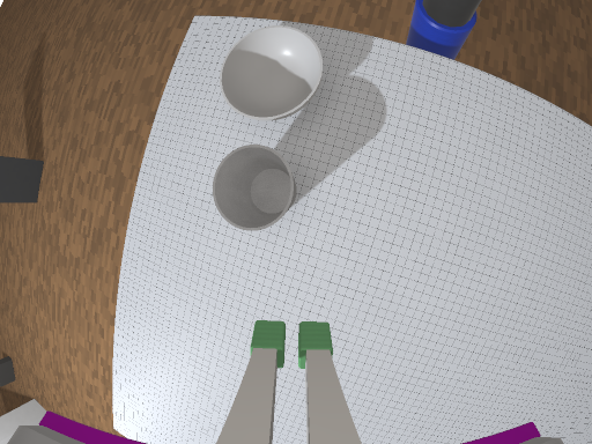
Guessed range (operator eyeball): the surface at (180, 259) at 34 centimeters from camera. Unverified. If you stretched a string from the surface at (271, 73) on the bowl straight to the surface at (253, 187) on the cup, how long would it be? approx. 16 centimeters
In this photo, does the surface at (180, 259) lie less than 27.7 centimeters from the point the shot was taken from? no
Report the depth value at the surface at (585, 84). approx. 84.7 centimeters
